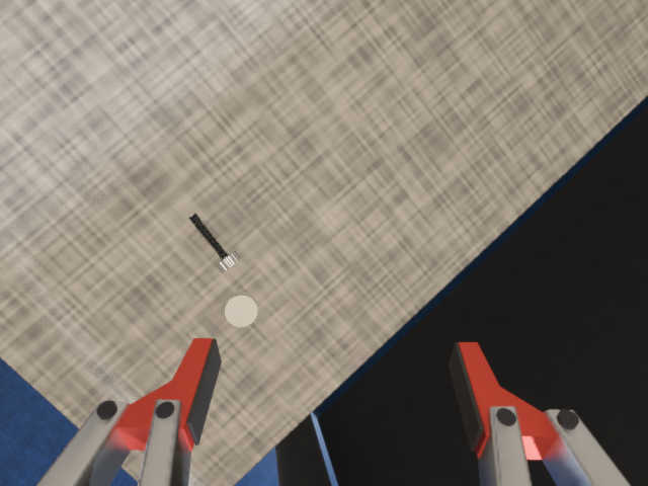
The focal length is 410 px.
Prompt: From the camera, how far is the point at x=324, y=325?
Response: 14 in

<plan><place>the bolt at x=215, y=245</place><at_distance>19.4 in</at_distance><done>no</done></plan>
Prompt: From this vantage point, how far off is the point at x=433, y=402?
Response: 31.8 in

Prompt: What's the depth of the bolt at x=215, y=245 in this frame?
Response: 12.7 in

